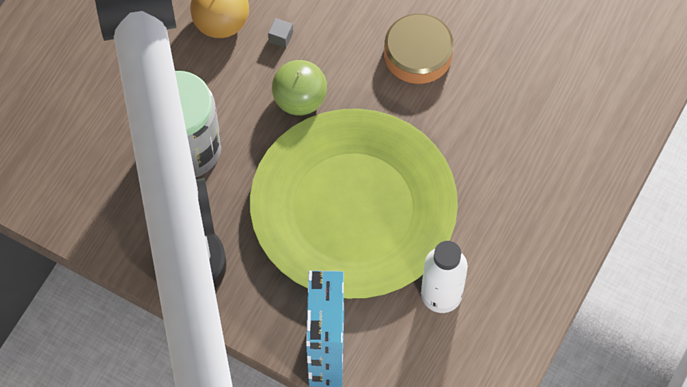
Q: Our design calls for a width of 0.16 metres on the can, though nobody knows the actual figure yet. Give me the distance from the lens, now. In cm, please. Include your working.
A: Actual size ~ 8.4 cm
Endpoints: (384, 48), (453, 48)
Size in the image = 453 - 384 = 69 px
Focal length ~ 1620 px
Depth = focal length * actual size / size in the image = 1620 * 8.4 / 69 = 197.2 cm
